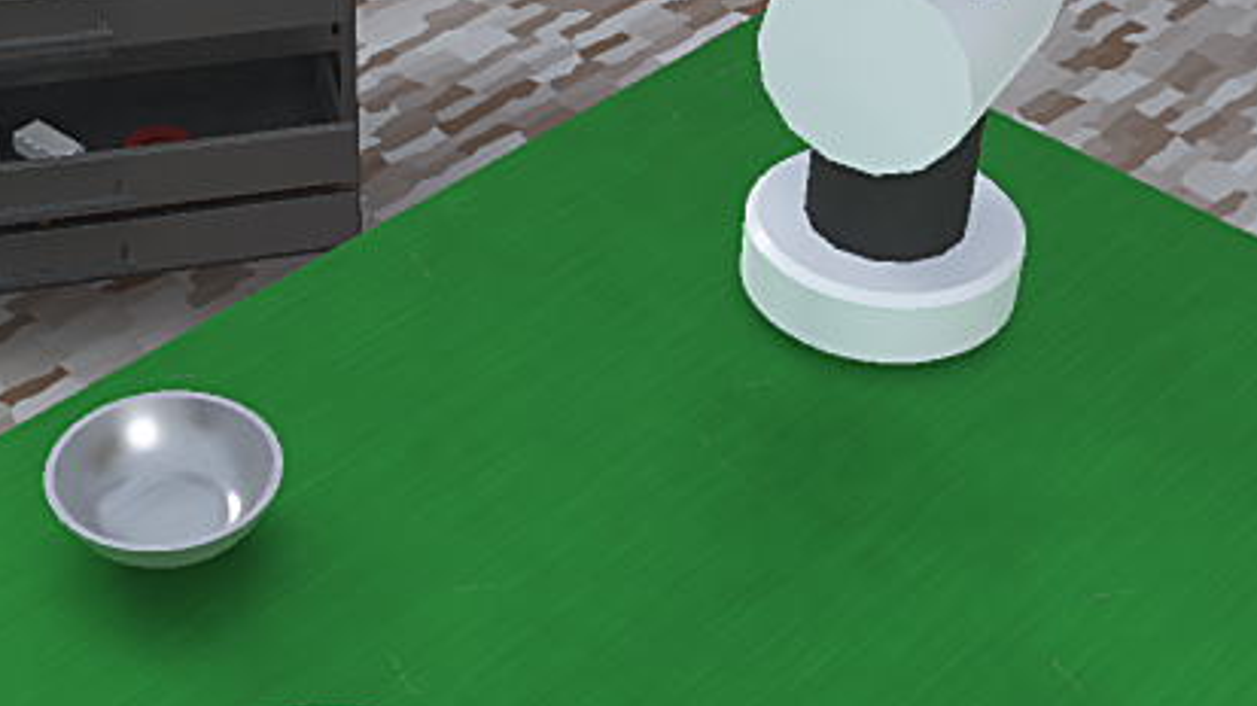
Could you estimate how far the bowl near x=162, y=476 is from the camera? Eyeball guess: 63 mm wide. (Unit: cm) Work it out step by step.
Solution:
Physical size: about 8.1 cm
Endpoints: (47, 480), (278, 480)
Apparent size = 278 - 47 = 231 px
Focal length: about 2290 px
Distance = focal length * physical size / apparent size = 2290 * 8.1 / 231 = 80.3 cm
